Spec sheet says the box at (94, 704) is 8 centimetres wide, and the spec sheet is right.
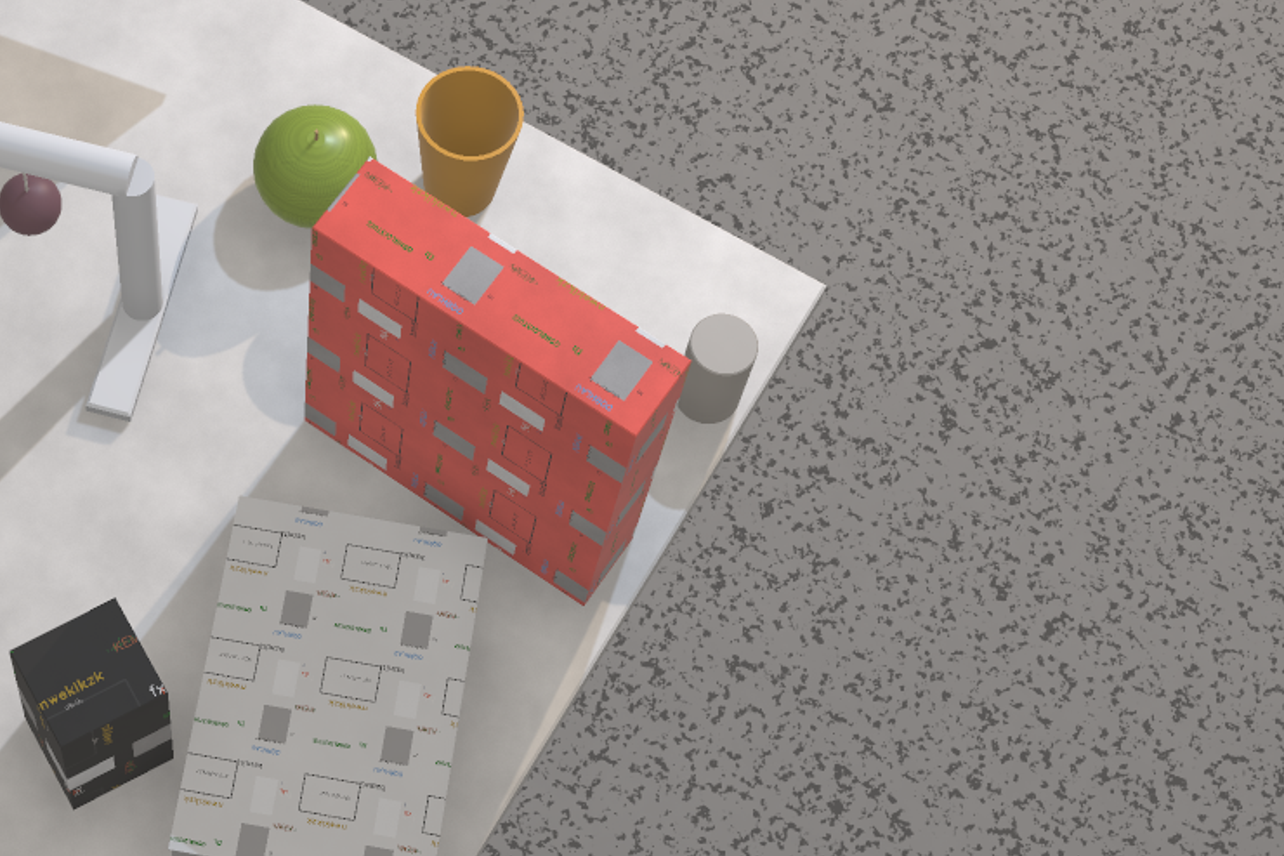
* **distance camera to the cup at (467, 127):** 195 centimetres.
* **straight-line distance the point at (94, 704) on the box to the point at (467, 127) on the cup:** 51 centimetres.
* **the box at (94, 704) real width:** 8 centimetres.
